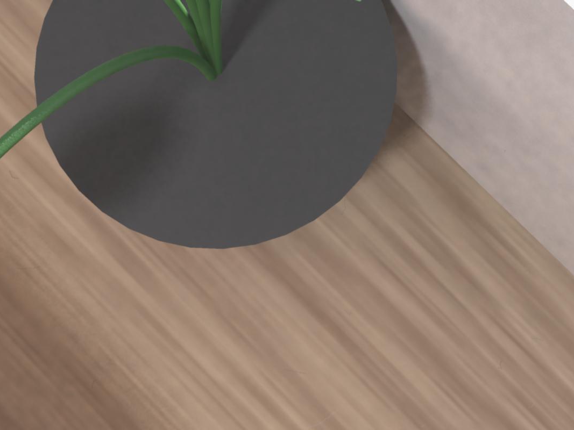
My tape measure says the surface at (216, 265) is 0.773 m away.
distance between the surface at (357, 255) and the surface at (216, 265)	0.086 m.
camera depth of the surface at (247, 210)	0.615 m.
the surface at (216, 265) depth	0.773 m.
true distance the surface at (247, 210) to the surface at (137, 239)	0.177 m.
